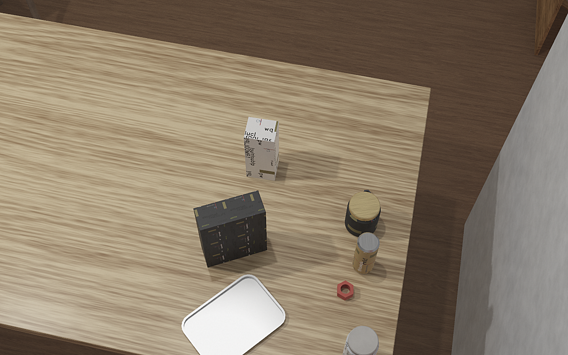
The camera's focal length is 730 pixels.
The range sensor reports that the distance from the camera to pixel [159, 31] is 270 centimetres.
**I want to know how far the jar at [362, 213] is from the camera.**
148 centimetres.

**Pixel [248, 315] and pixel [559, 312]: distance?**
60 centimetres.

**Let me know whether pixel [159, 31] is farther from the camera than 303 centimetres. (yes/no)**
No.

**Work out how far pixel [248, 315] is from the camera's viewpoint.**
146 centimetres.

